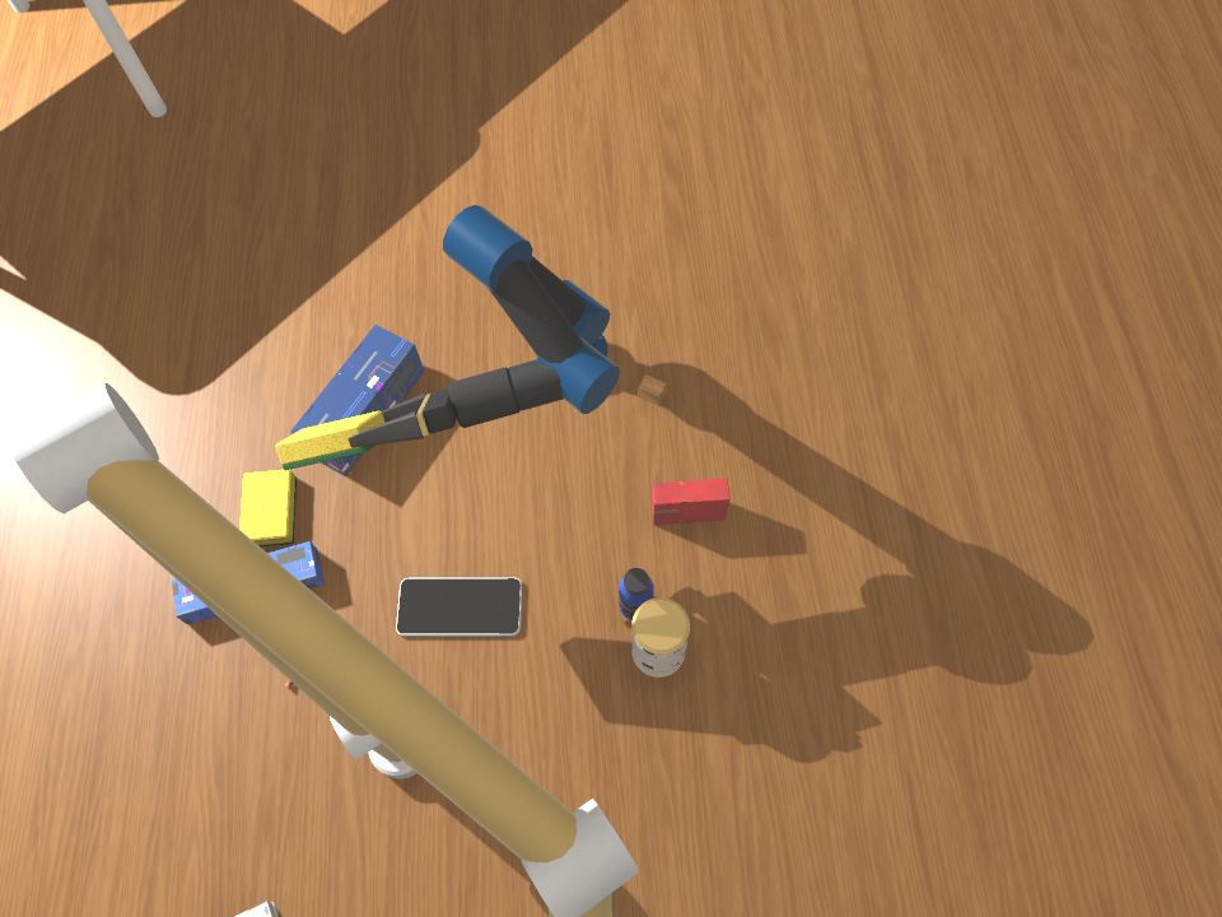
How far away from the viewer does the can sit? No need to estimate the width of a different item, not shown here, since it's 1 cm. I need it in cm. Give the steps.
Actual size ≈ 6.3 cm
Edges: (632, 637), (688, 637)
Size in pixels = 688 − 632 = 56 px
Focal length ≈ 1000 px
Depth = focal length × actual size / size in pixels = 1000 × 6.3 / 56 = 112.5 cm
